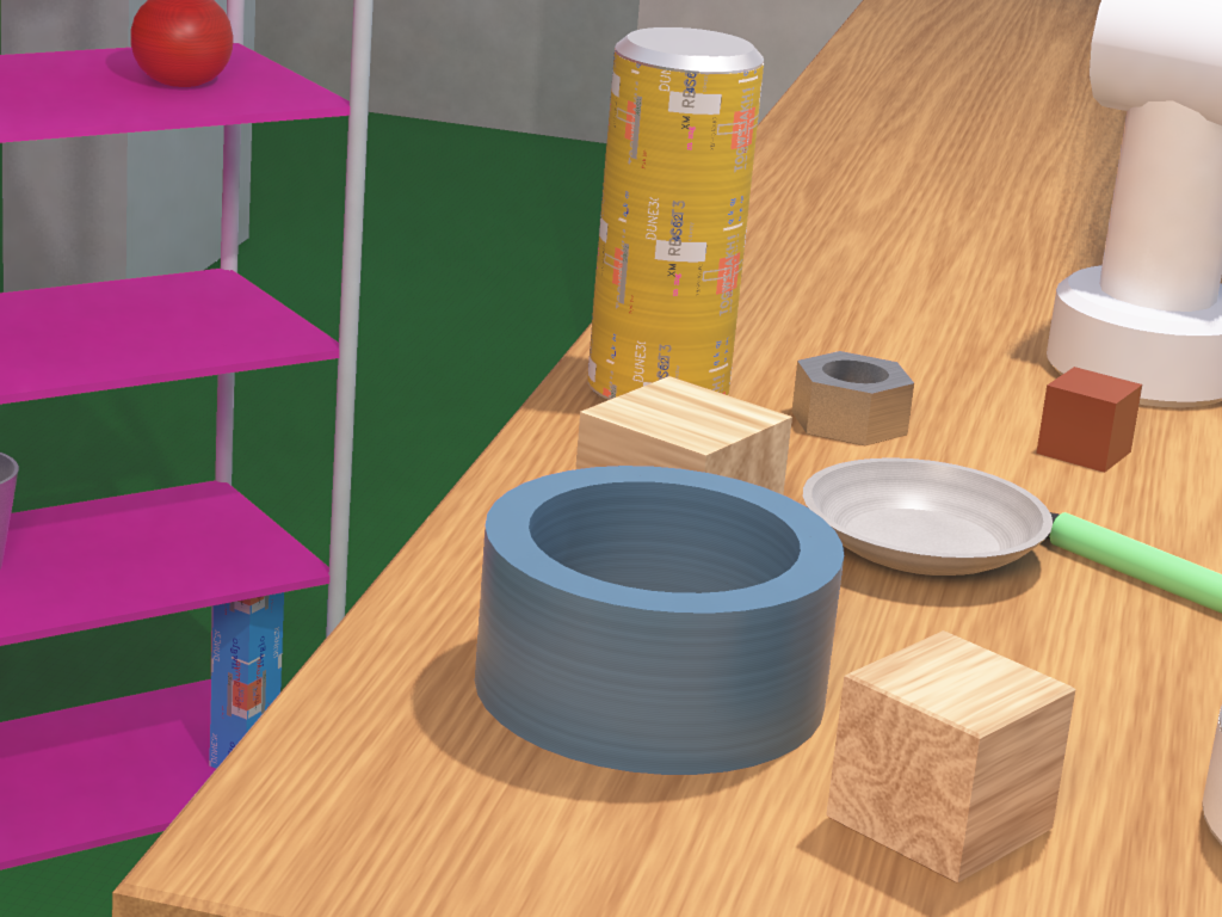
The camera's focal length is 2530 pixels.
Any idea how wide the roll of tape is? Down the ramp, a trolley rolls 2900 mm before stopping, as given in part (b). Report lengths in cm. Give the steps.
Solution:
Distance from the camera ≈ 69.4 cm
Edge pixels: (480, 605), (834, 635)
Span in pixels = sqrt((834 - 480)^2 + (635 - 605)^2) = 355 px
Actual span = distance from the camera * span in pixels / focal length = 69.4 * 355 / 2530 = 9.7 cm
